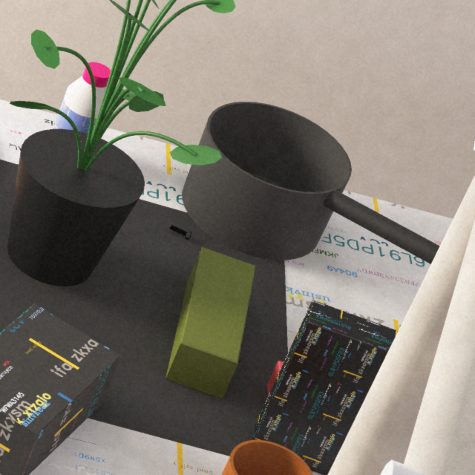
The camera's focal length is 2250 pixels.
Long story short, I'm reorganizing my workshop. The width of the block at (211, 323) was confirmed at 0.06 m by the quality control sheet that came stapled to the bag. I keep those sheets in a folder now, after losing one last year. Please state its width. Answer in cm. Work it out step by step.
Real size ≈ 6.0 cm, as given
So the width is 6.0 cm.
